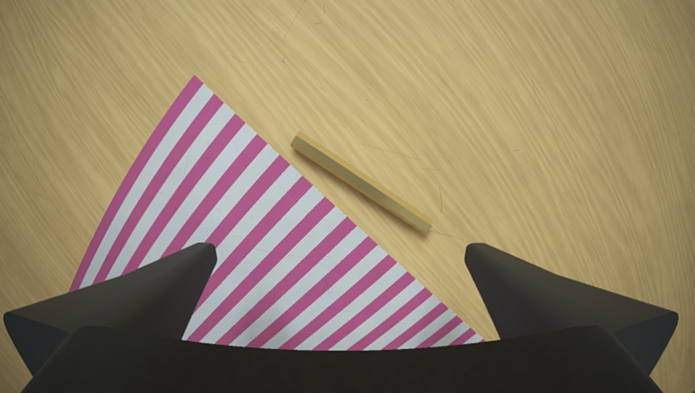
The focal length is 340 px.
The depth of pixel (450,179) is 15.4 centimeters.
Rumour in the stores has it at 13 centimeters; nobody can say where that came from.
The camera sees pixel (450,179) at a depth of 15.4 centimeters.
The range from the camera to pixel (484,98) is 14.3 centimeters.
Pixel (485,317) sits 17.6 centimeters from the camera.
